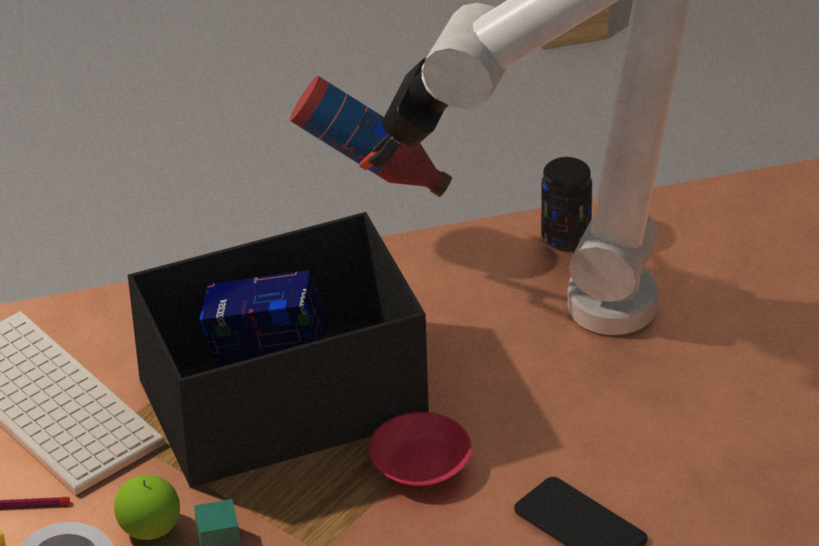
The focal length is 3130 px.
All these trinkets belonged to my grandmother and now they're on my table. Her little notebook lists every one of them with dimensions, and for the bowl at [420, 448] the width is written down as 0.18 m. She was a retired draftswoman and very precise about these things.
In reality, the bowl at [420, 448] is 0.18 m wide.
